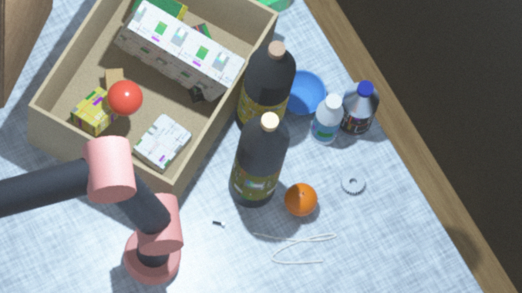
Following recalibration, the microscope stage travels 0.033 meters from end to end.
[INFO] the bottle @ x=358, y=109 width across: 0.06 meters
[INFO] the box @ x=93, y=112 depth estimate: 4.19 meters
